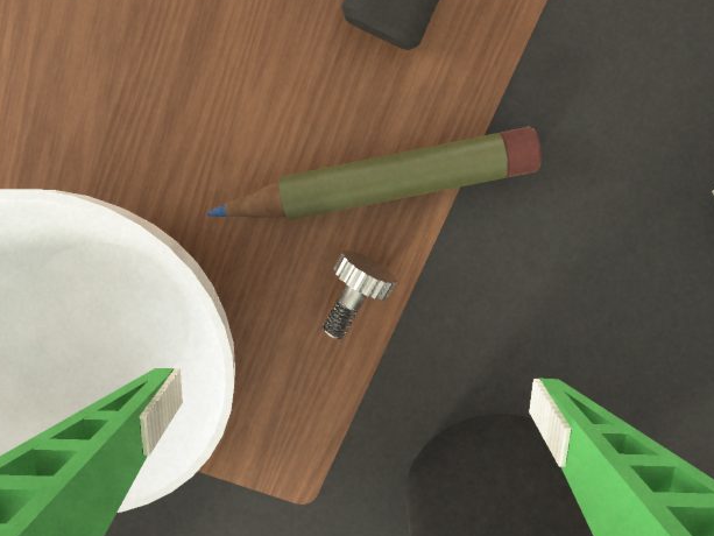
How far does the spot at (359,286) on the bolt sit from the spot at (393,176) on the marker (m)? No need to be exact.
0.04 m.
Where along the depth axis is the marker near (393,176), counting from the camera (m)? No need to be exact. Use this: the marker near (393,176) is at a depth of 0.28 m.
0.28 m.
